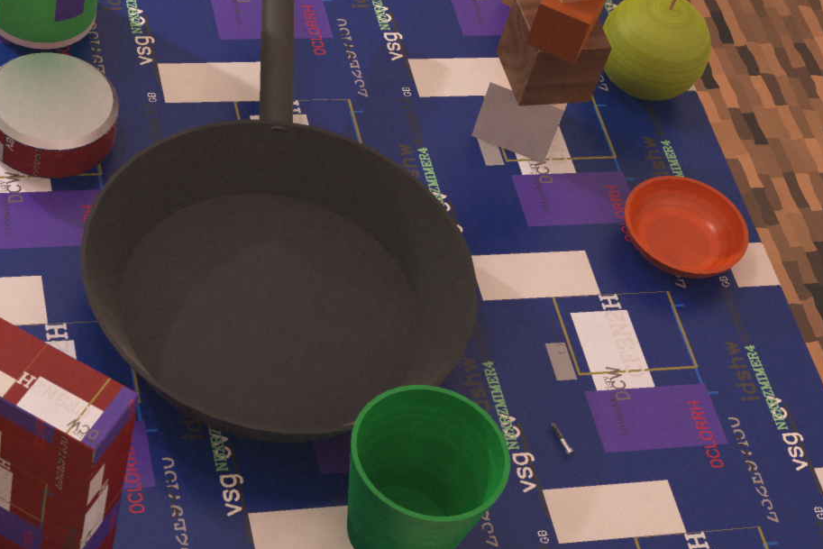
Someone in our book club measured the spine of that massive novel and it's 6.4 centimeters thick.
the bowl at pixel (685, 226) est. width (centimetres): 8.3
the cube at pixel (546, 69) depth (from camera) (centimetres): 121.1
